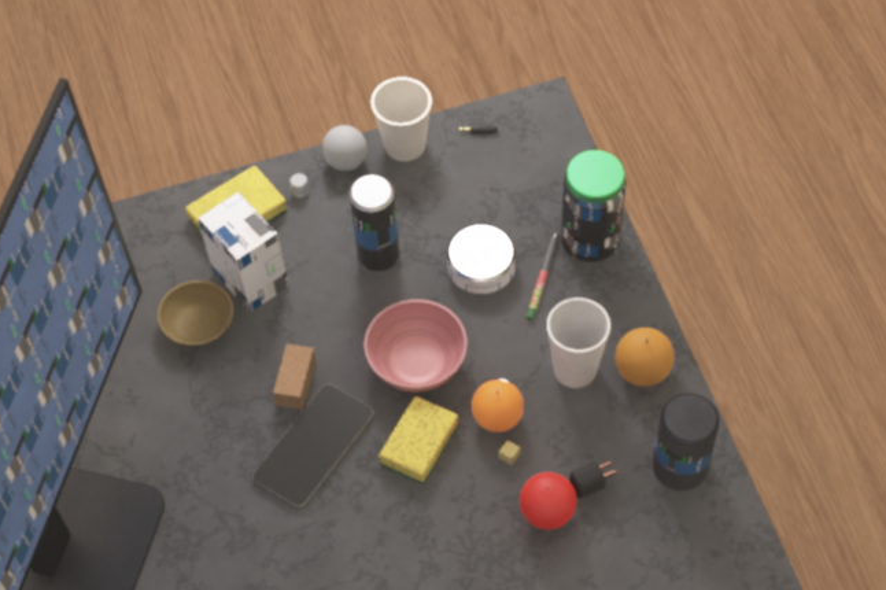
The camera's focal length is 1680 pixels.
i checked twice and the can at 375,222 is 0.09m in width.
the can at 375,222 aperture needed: 0.09m
